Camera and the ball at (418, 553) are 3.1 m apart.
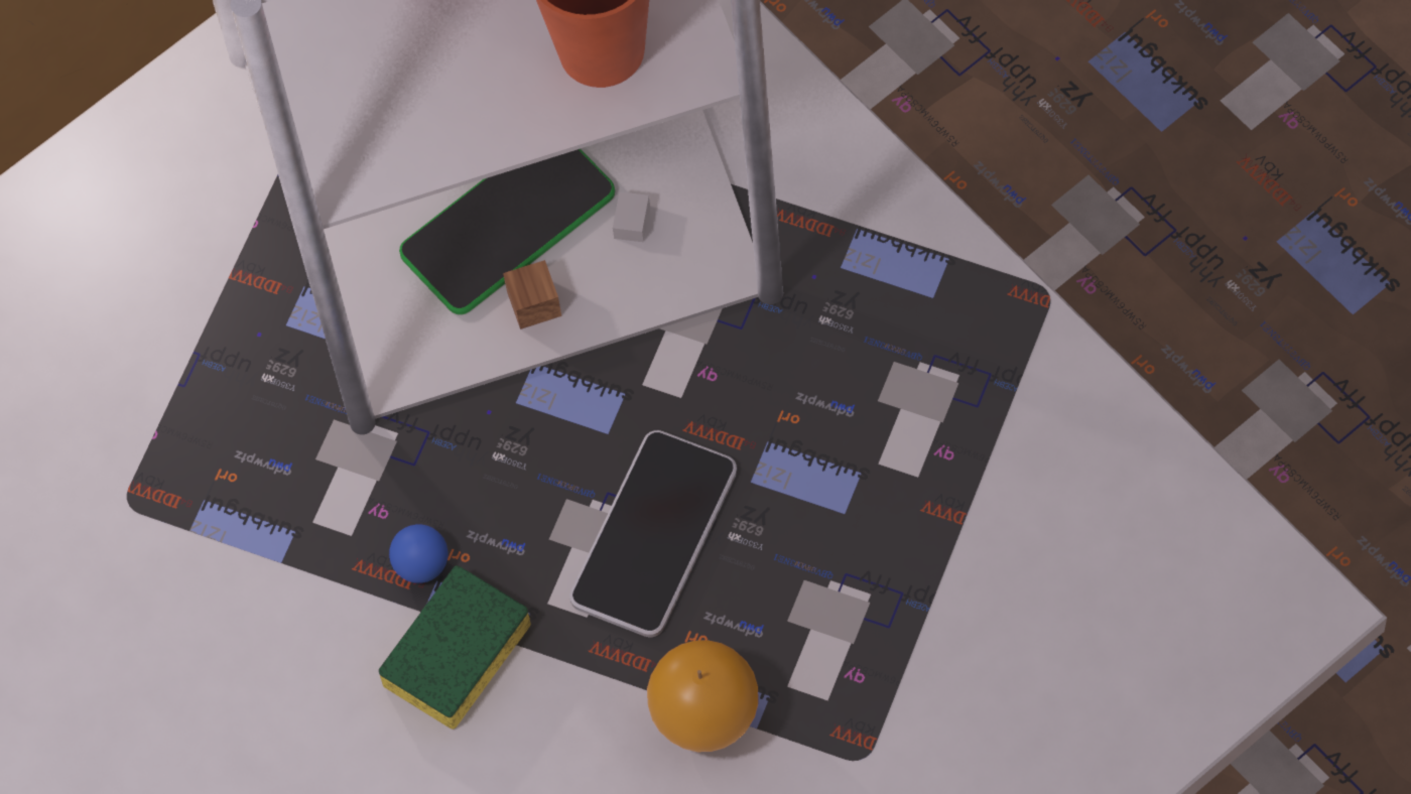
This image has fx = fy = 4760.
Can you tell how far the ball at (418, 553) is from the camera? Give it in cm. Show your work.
Distance from the camera ≈ 310.0 cm (as stated)
Answer: 310.0 cm
